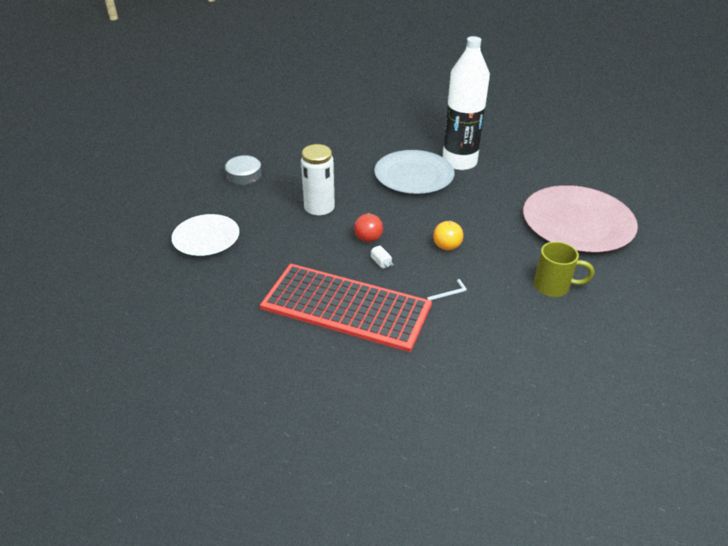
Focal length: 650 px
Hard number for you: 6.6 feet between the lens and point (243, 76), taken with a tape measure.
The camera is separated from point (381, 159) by 5.3 feet.
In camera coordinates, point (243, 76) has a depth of 6.6 feet.
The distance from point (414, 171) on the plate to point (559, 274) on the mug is 1.7 feet.
